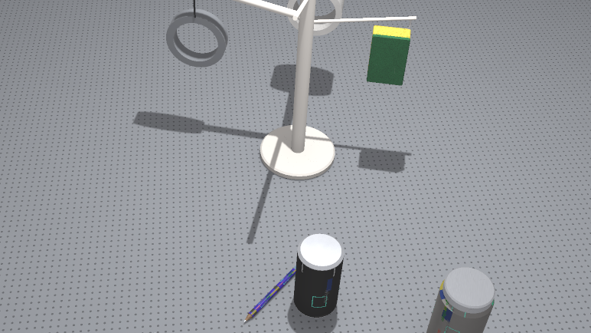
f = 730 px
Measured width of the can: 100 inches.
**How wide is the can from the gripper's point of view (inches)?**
It looks closer to 2.5 inches, so I'd double-check that 100 inches.

